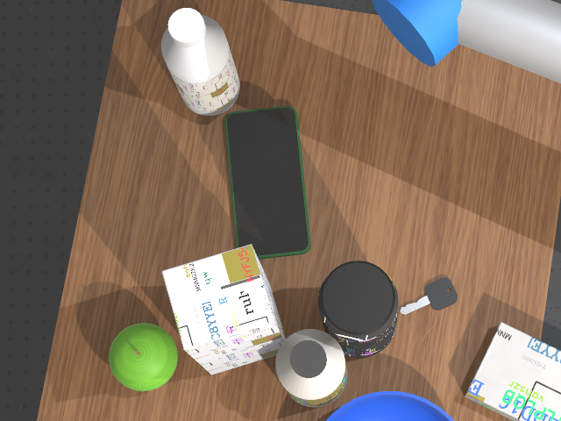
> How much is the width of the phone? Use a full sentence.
The phone has a width of 6.7 centimeters.
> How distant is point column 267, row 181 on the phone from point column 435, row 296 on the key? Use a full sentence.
Measured in 3D, the distance from point column 435, row 296 on the key to point column 267, row 181 on the phone is 18.7 centimeters.
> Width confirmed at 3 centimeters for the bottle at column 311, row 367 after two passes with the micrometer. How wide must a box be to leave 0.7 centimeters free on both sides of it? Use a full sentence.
It works out to 4.4 centimeters.
